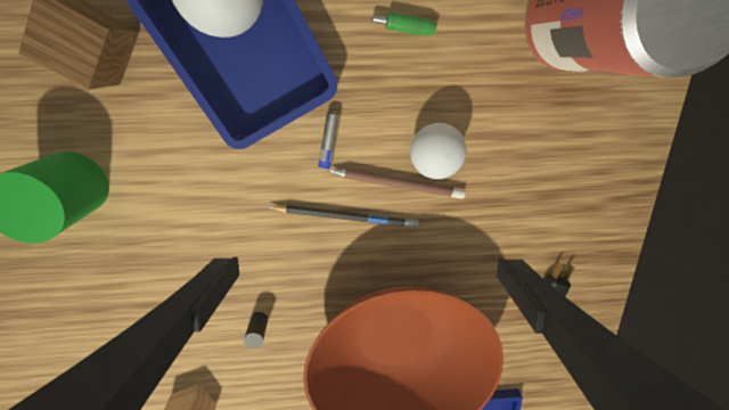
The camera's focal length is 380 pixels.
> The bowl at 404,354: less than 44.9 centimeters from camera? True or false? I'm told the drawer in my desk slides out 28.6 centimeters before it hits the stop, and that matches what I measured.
True
